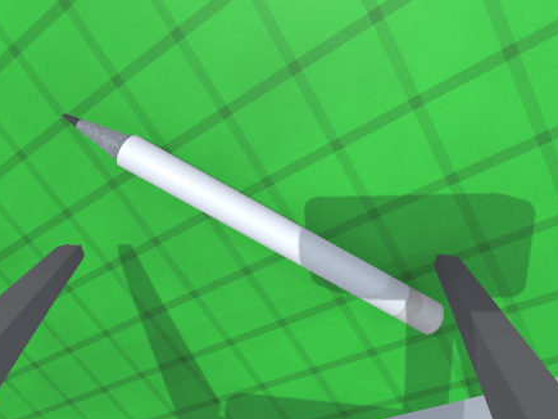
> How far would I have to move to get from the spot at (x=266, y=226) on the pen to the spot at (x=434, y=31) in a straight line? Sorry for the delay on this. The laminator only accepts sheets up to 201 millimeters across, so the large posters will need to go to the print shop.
69 millimeters
